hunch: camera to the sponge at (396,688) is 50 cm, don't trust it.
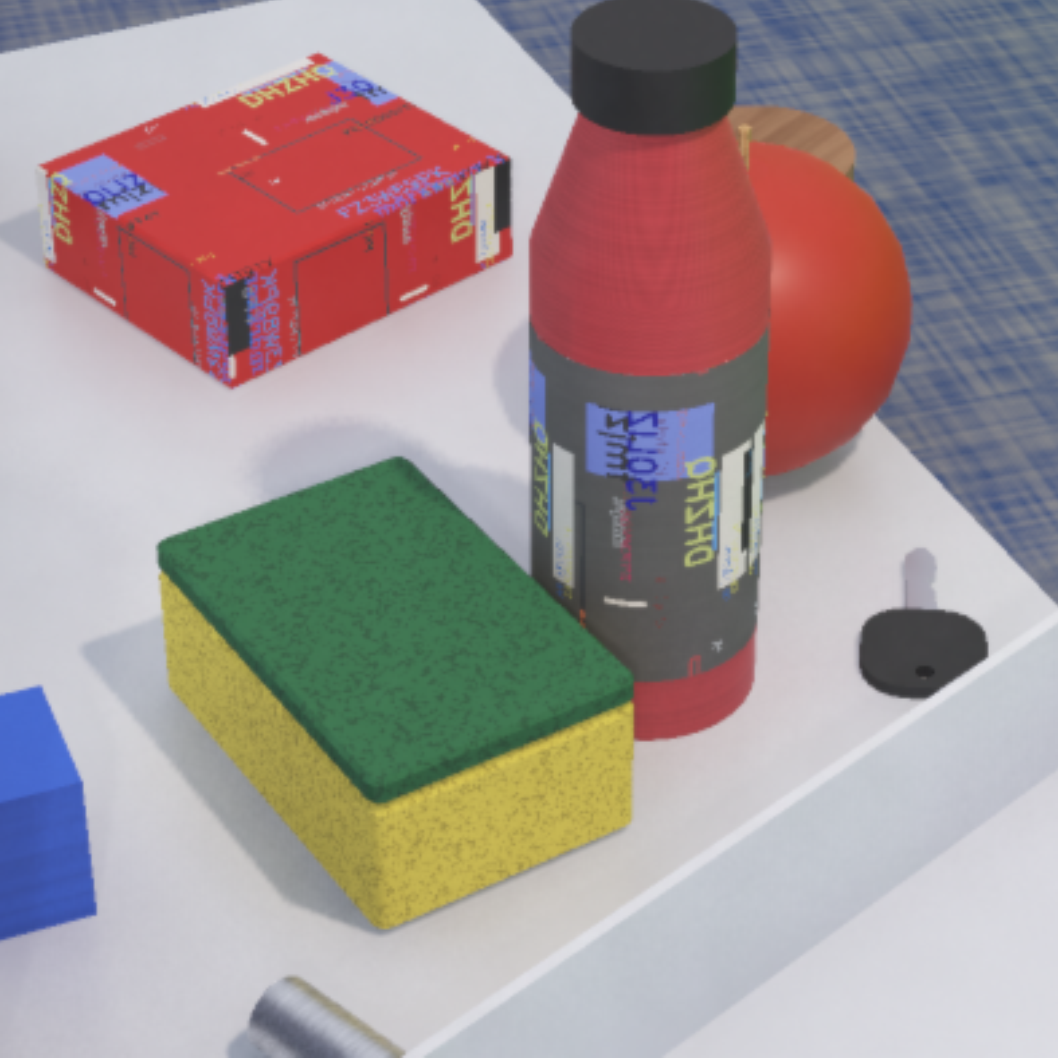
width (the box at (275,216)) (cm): 10
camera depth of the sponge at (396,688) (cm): 59
